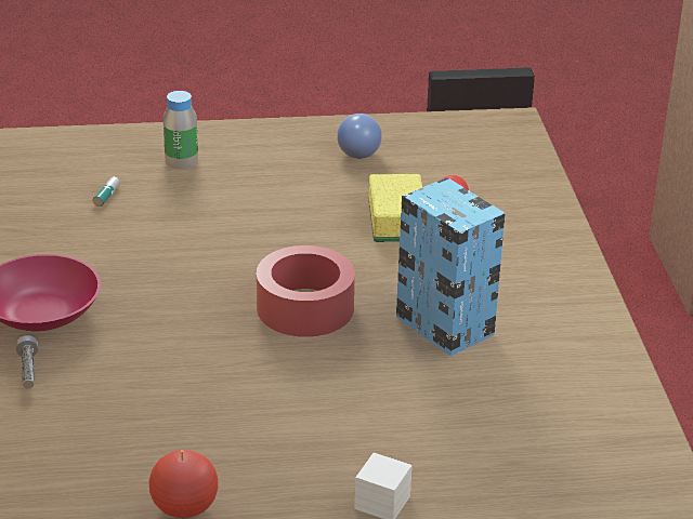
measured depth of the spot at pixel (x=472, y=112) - 7.2 feet
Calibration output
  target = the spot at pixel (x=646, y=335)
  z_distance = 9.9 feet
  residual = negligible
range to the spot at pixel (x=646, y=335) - 9.9 feet
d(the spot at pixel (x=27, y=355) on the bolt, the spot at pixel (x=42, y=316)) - 0.3 feet
